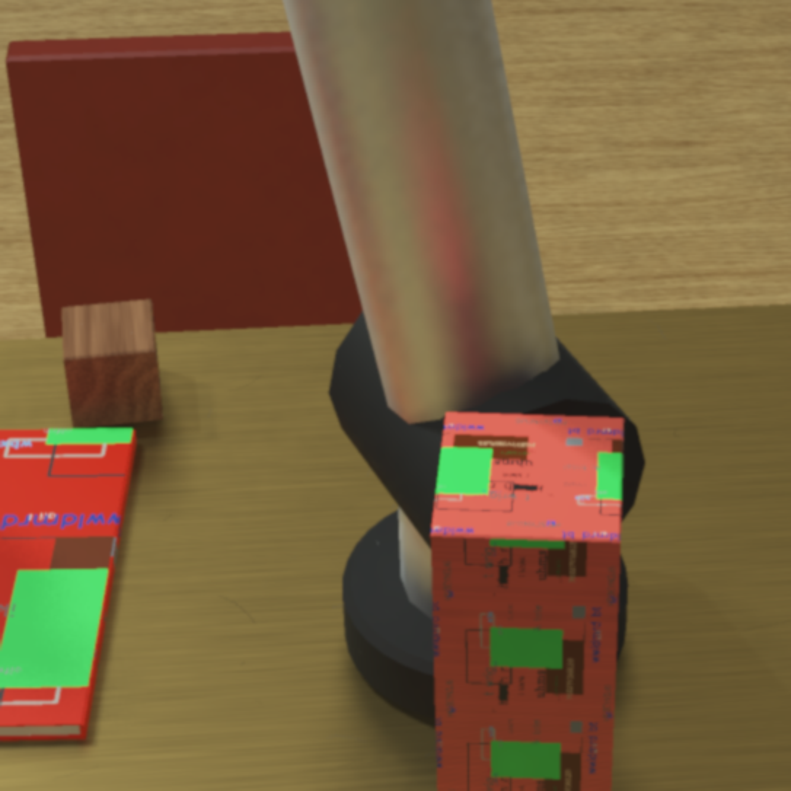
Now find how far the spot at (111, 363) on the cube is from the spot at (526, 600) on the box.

403 mm

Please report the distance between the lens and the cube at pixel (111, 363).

1197 mm

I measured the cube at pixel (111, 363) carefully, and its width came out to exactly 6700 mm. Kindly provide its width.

I think there's been a mix-up: it looks like 47 mm, not 6700 mm.

